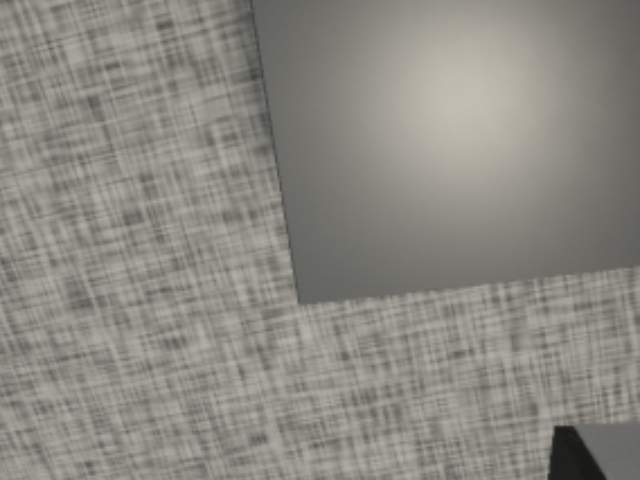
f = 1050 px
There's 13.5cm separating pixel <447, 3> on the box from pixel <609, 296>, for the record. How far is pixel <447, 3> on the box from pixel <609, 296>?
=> 13.5cm
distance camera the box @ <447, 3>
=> ~22.1cm
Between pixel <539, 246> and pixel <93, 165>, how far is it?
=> ~13.3cm
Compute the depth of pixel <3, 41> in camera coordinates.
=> ~28.9cm
